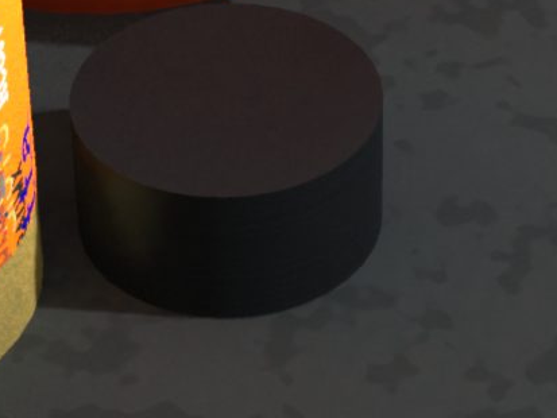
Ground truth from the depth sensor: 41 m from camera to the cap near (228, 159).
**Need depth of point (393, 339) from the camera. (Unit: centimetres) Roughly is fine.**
41 cm.

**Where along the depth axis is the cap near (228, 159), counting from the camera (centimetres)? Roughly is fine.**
It looks closer to 41 cm, so I'd double-check that 41 m.

